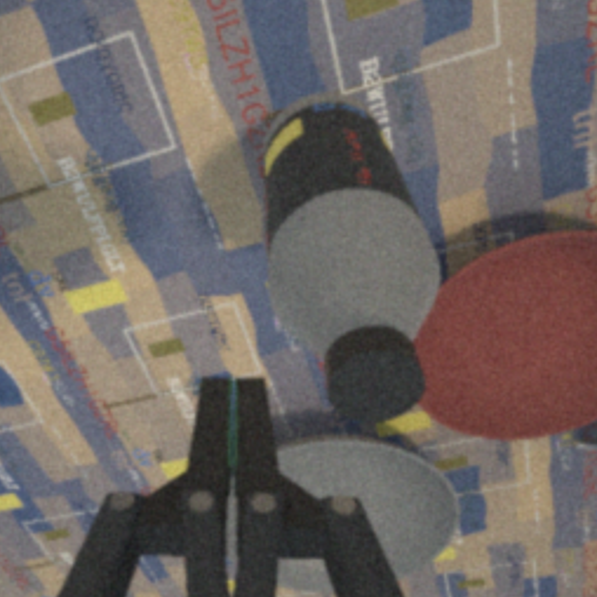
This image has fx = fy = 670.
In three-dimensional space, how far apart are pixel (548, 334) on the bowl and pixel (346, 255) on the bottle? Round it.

Somewhere around 25 centimetres.

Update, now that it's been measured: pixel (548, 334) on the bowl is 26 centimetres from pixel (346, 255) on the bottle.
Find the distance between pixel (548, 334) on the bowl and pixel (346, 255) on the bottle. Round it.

I get 26 centimetres.

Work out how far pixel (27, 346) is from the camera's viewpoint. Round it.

That's 43 centimetres.

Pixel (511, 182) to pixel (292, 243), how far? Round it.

19 centimetres

